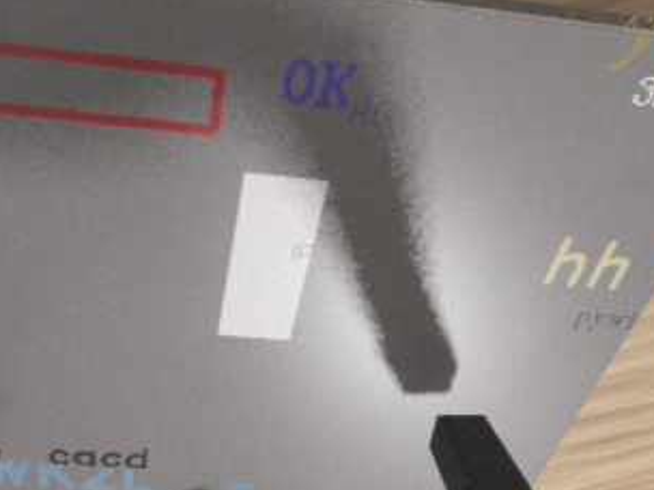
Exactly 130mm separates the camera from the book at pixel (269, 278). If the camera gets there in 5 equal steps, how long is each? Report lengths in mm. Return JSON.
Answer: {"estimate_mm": 26}
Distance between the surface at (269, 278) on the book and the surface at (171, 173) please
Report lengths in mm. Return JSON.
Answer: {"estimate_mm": 30}
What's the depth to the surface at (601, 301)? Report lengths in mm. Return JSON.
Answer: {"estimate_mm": 150}
